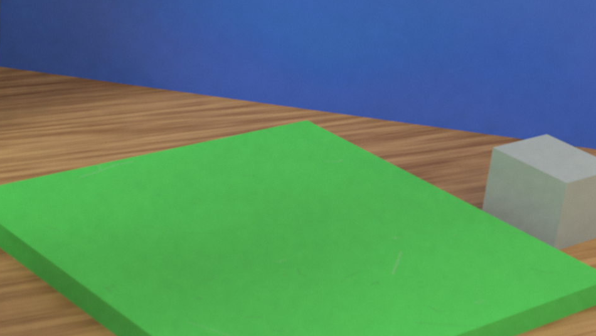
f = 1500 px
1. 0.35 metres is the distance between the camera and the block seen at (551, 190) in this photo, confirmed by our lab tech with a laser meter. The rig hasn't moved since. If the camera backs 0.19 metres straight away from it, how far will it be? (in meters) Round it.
0.54 metres.
